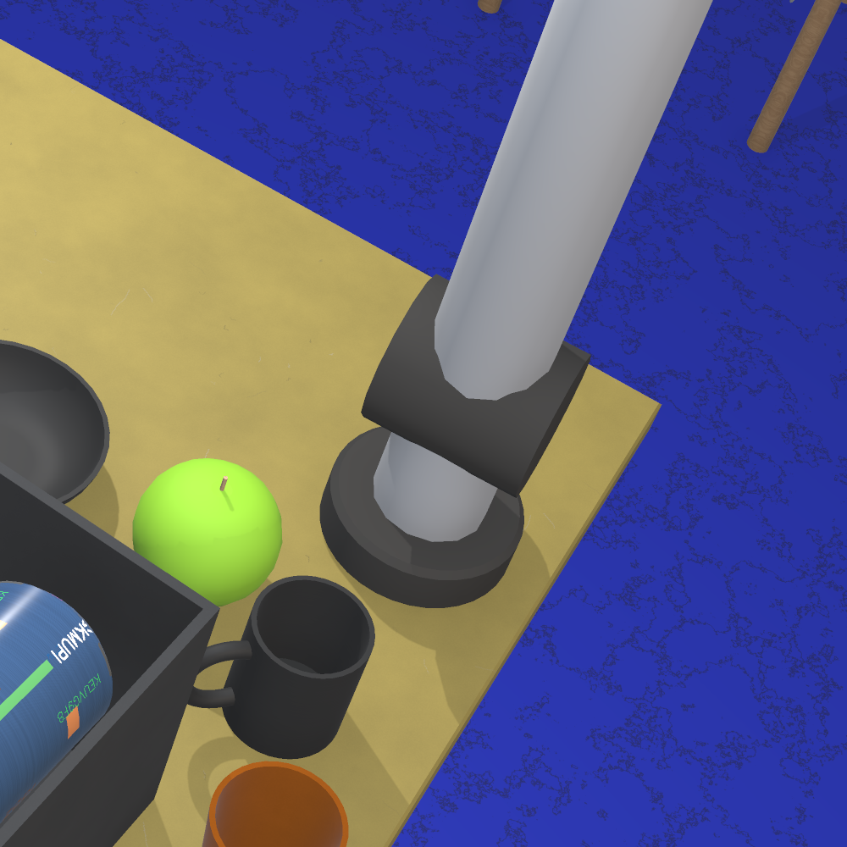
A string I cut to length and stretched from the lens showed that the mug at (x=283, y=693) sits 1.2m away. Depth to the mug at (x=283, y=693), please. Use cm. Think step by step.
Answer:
Depth = 120.0 cm (your figure)
There's nothing to calculate: the depth is 120.0 cm.
